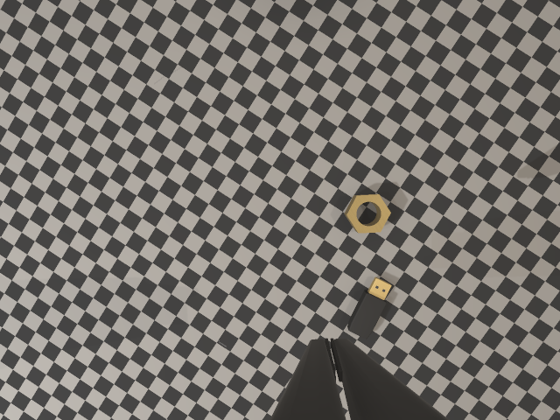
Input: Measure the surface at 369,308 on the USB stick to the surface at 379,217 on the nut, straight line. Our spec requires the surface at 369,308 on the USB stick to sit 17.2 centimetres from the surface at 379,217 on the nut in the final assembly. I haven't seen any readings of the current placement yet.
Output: Around 6.4 centimetres, point to point.
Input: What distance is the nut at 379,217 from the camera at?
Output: Looks like 23.8 centimetres.
